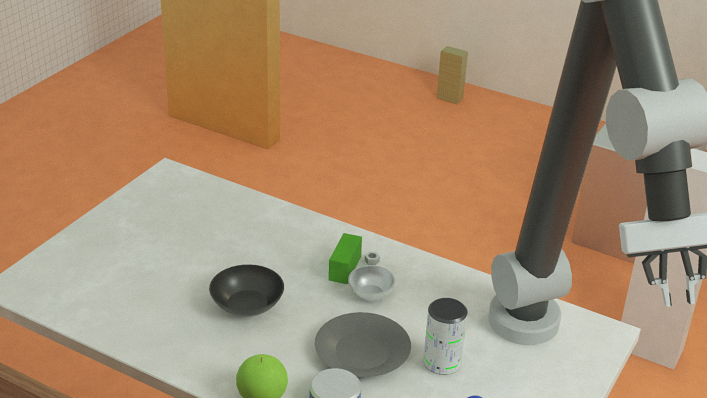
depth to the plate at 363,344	1.88m
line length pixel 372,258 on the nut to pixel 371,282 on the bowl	0.07m
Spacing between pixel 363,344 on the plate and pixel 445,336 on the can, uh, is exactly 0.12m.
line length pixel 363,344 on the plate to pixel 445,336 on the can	0.12m
